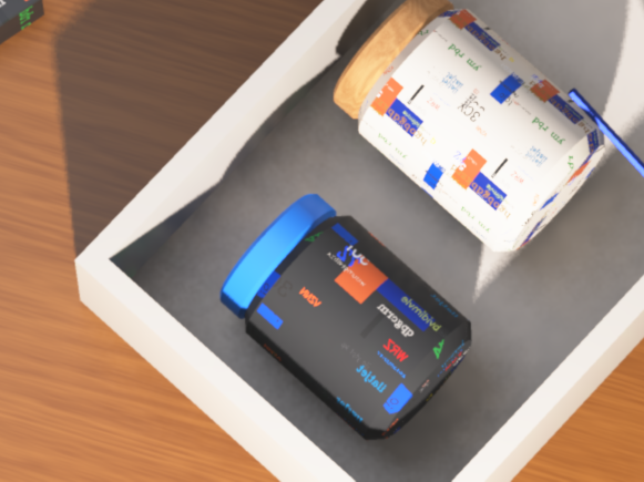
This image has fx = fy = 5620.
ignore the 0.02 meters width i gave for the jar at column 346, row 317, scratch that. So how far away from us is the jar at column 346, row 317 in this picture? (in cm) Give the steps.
Actual size ~ 7.0 cm
Endpoints: (293, 374), (397, 258)
Apparent size = sqrt((397 - 293)**2 + (374 - 258)**2) = 156 px
Depth = focal length * actual size / apparent size = 5620 * 7.0 / 156 = 252.2 cm
